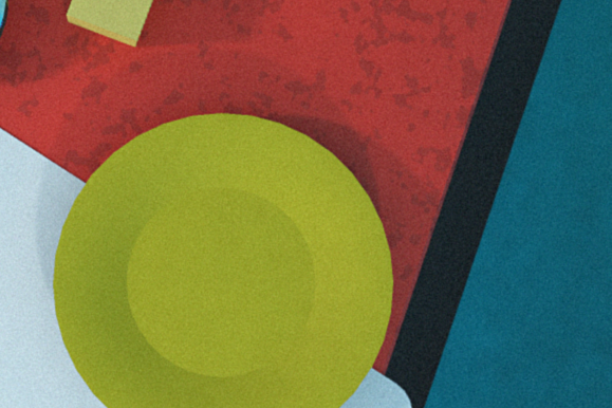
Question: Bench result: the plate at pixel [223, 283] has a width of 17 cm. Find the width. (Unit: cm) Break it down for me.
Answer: Actual size ≈ 17.0 cm (as stated)
No estimate is needed, so the answer is 17.0 cm.
